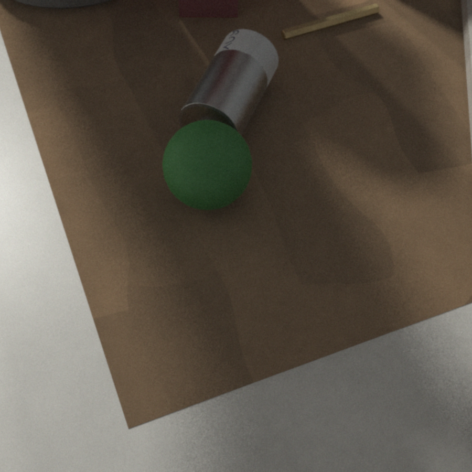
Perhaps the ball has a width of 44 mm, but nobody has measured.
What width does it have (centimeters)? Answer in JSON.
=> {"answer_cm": 4.1}
